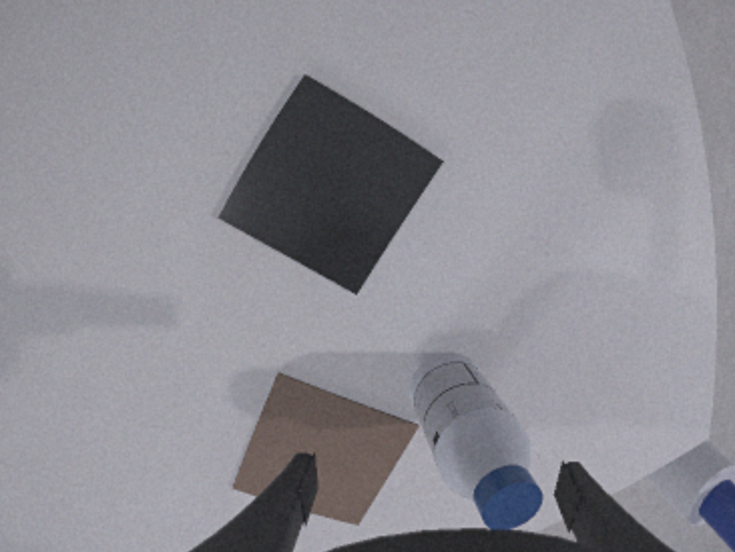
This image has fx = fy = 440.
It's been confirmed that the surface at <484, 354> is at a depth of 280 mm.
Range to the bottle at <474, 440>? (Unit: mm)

191

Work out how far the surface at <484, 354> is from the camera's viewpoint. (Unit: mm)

280

